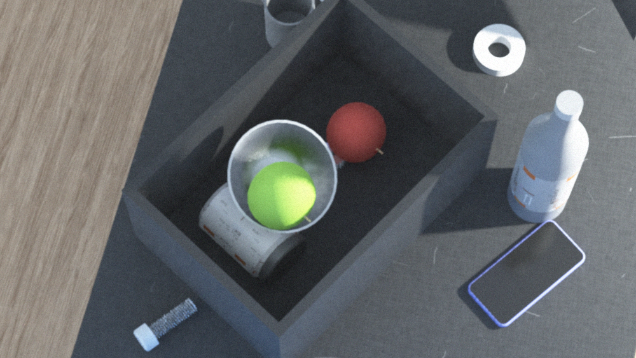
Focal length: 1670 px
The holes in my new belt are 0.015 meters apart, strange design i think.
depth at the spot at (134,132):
2.9 meters.
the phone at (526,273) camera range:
2.1 meters.
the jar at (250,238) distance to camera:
2 meters.
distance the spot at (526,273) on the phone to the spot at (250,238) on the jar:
0.4 meters.
